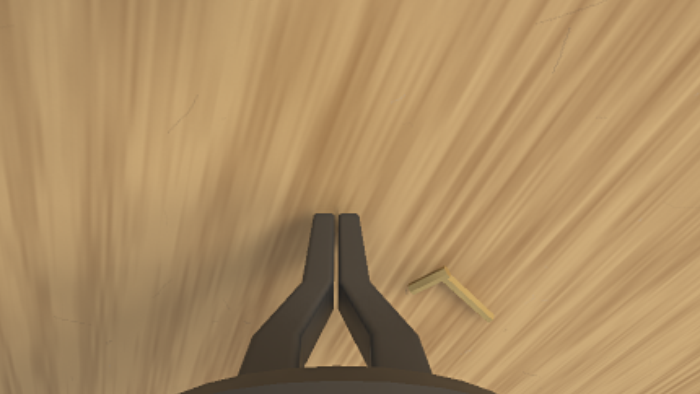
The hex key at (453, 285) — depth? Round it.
I'd say 0.15 m.
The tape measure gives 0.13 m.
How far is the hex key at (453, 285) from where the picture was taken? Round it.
That's 0.13 m.
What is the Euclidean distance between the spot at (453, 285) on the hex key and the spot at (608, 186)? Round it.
0.05 m
